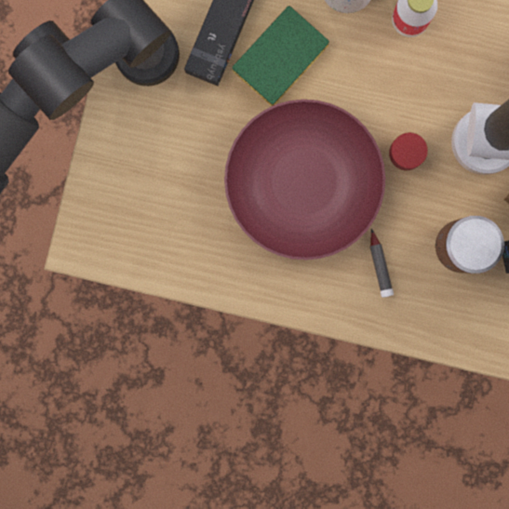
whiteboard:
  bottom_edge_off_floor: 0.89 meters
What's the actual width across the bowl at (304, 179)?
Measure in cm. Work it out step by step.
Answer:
Depth ~ 161.2 cm
Opposite edges: (248, 123), (361, 236)
Size in pixels = sqrt((361 - 248)**2 + (236 - 123)**2) = 160 px
Focal length ~ 1330 px
Physical size = depth * size in pixels / focal length = 161.2 * 160 / 1330 = 19.4 cm
